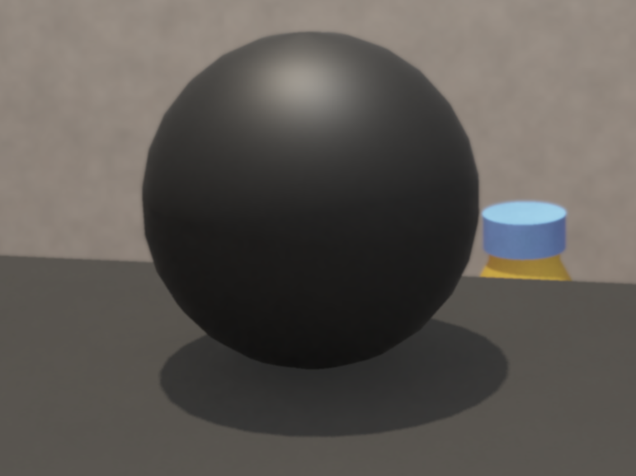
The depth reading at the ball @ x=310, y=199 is 30.5 centimetres.
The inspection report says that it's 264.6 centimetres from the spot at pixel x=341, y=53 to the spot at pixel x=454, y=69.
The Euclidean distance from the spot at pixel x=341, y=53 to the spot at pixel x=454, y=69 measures 264.6 centimetres.
